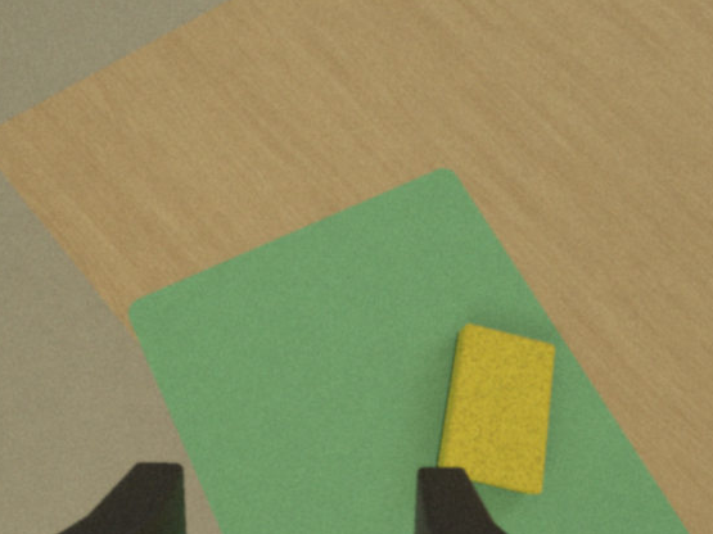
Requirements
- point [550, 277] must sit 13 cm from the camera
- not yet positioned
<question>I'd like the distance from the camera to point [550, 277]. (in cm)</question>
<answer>Depth: 49 cm.</answer>
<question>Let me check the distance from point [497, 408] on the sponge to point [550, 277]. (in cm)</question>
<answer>I get 14 cm.</answer>
